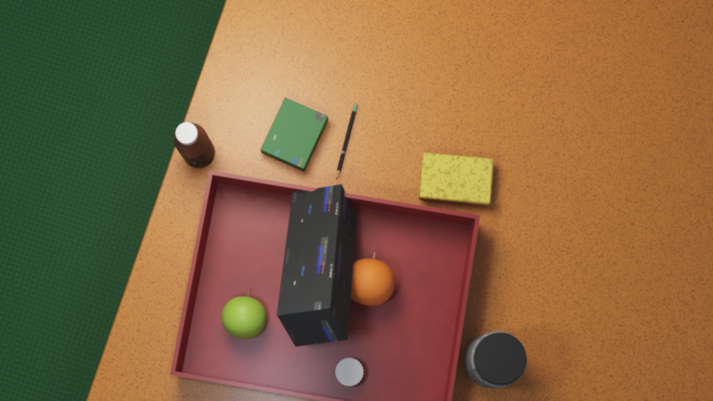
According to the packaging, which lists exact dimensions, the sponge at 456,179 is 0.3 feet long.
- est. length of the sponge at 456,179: 0.3 feet
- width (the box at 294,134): 0.2 feet
